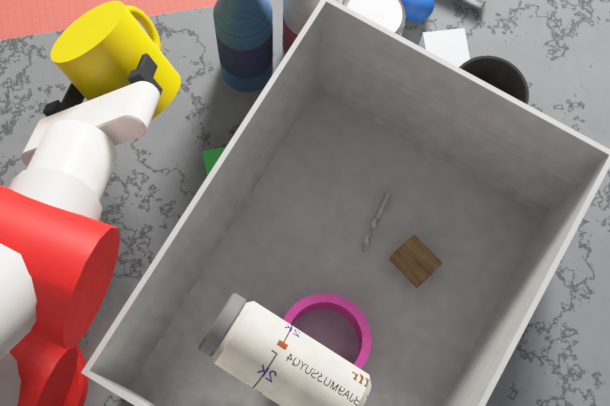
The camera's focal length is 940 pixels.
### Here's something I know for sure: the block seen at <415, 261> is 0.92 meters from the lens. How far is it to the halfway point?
0.46 meters.

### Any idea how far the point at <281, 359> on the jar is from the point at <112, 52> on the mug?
0.294 meters.

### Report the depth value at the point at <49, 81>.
0.986 meters.

